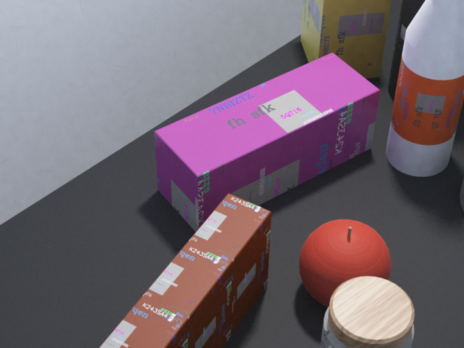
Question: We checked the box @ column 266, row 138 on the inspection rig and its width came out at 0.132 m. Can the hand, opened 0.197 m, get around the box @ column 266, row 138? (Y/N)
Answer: Y

